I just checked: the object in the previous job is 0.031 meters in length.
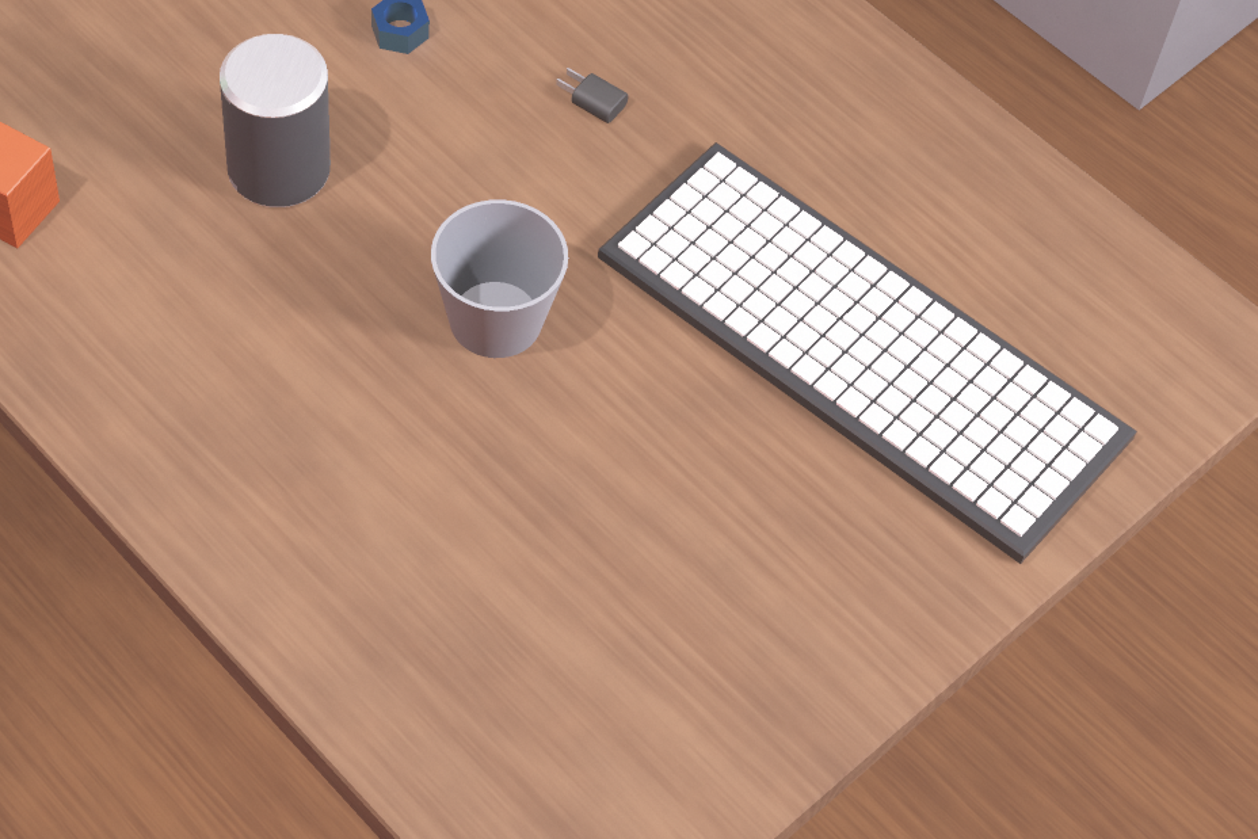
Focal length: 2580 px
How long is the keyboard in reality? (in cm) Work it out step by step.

Depth: about 174.8 cm
Opposite edges: (660, 194), (1079, 498)
Size in the image = sqrt((1079 - 660)^2 + (498 - 194)^2) = 518 px
True size = depth * size in the image / focal length = 174.8 * 518 / 2580 = 35.1 cm
